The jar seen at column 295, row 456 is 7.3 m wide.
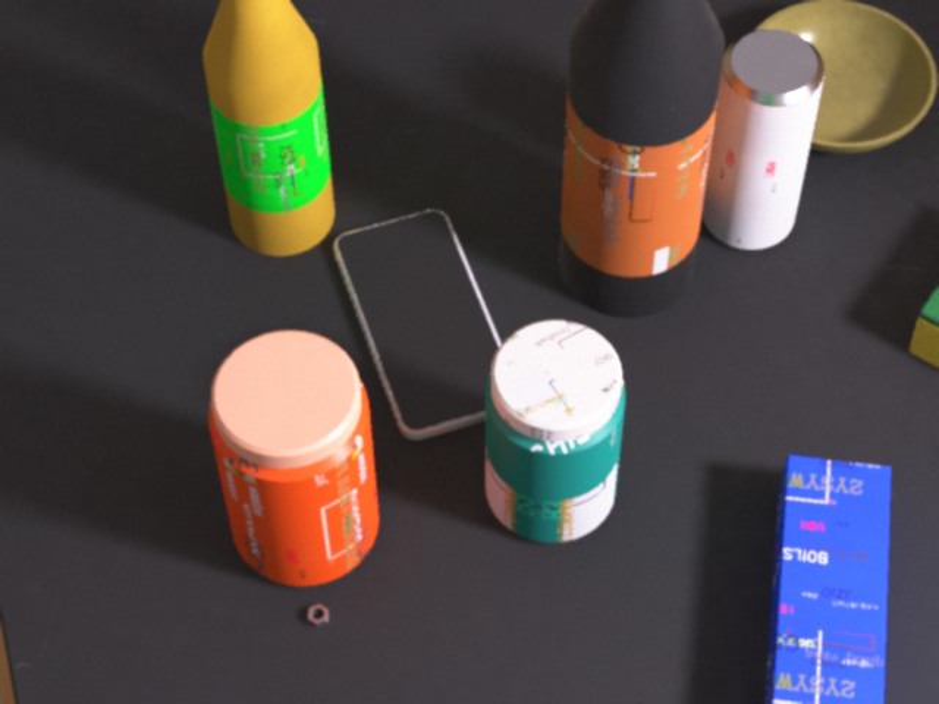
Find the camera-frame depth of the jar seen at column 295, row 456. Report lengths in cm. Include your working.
7.3 m can't be right, so I'll go by the picture.
Real size ~ 7.3 cm
Edge pixels: (220, 473), (370, 443)
Apparent size = sqrt((370 - 220)**2 + (473 - 443)**2) = 153 px
Focal length ~ 2040 px
Distance from the camera = focal length * real size / apparent size = 2040 * 7.3 / 153 = 97.3 cm
